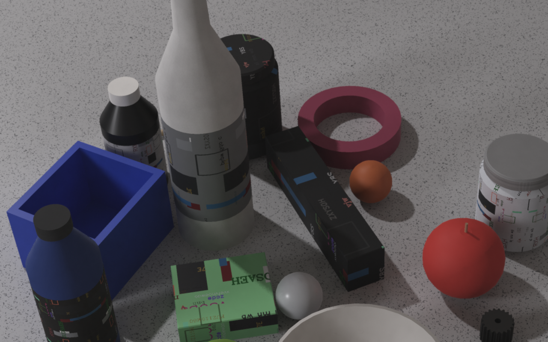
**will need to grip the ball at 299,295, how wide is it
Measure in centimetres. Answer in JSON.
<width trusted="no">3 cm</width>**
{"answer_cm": 4}

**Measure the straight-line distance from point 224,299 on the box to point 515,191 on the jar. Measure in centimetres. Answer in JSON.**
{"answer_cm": 28}

